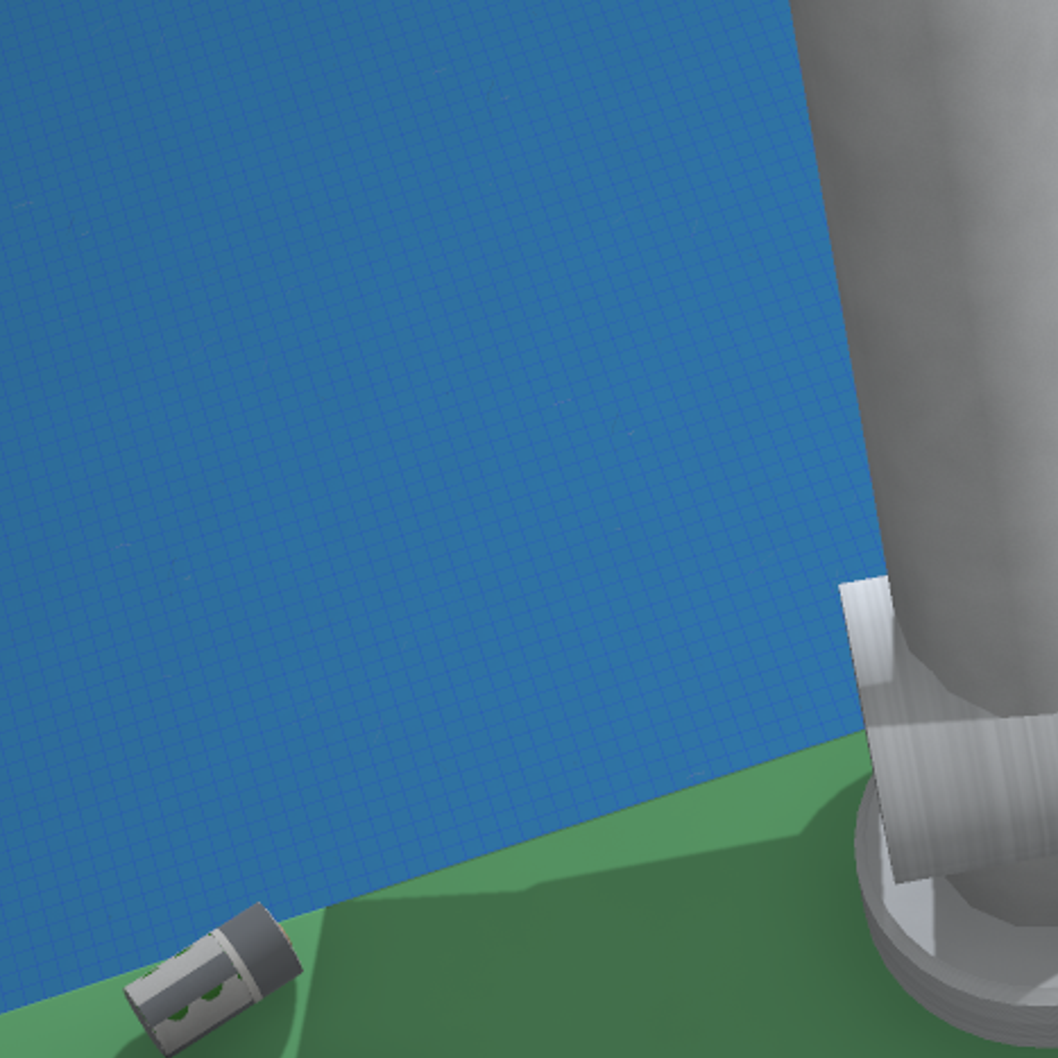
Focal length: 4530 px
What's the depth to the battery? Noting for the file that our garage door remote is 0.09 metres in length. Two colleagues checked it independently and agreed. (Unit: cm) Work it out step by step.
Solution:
Physical size ≈ 5.1 cm
Opposite edges: (142, 1026), (283, 934)
Apparent size = √((283 - 142)² + (1026 - 934)²) = 168 px
Distance from the camera = focal length × physical size / apparent size = 4530 × 5.1 / 168 = 137.5 cm
